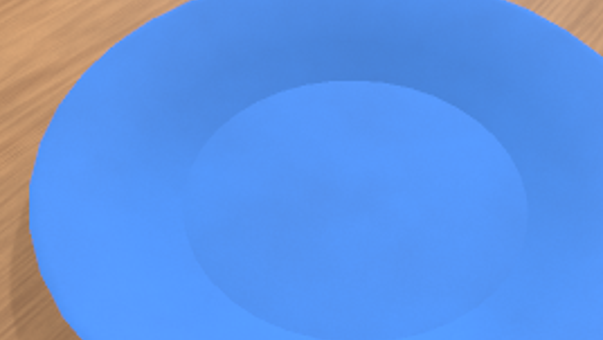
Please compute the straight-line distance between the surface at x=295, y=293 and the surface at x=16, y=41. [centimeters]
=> 14.8 centimeters
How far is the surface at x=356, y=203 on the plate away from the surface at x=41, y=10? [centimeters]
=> 14.8 centimeters
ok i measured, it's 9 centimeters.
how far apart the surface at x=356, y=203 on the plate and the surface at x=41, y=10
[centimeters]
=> 9 centimeters
